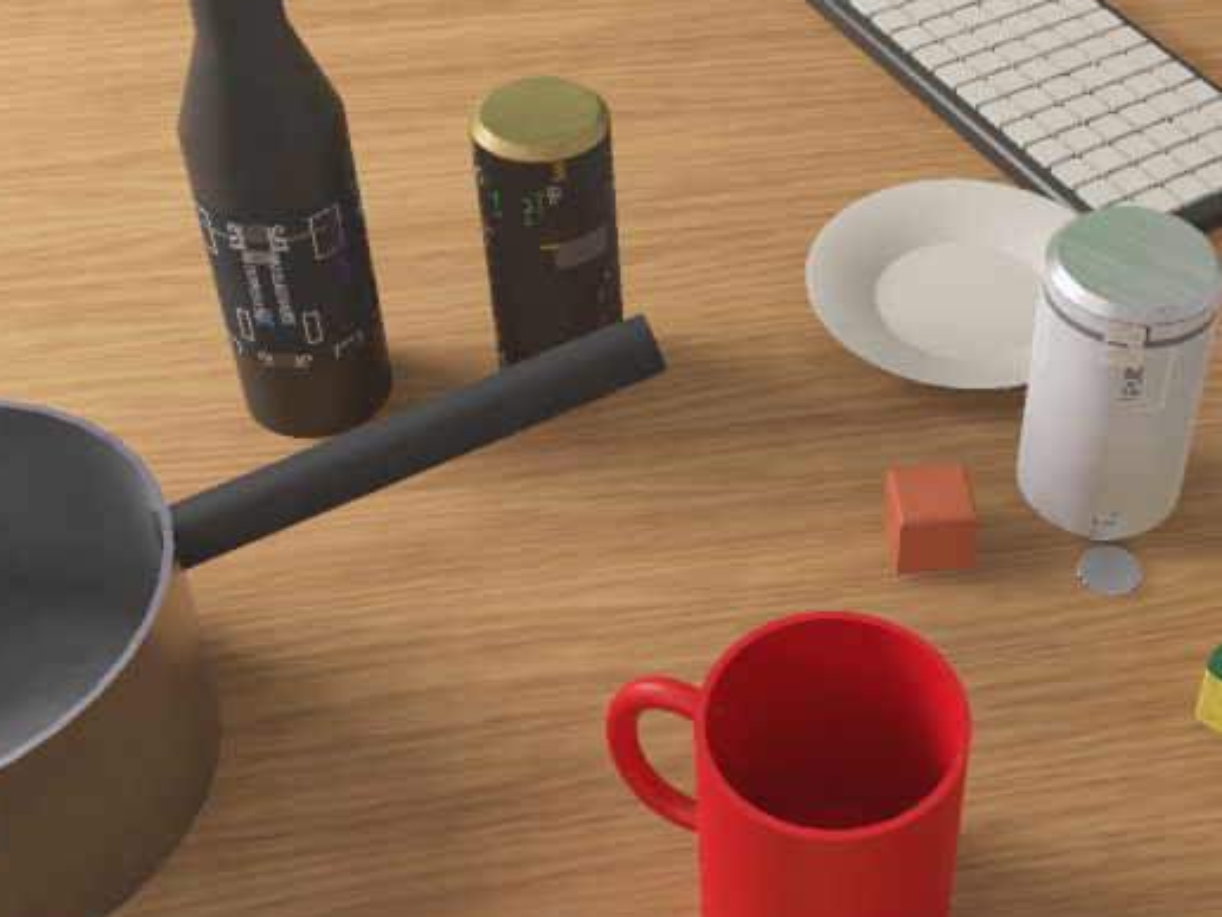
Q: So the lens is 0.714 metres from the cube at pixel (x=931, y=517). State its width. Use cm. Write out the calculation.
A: Distance from the camera = 71.4 cm (given)
Edges: (887, 521), (976, 513)
Apparent size = √((976 - 887)² + (521 - 513)²) = 89 px
Focal length ≈ 1890 px
True size = distance from the camera · apparent size / focal length = 71.4 · 89 / 1890 = 3.4 cm
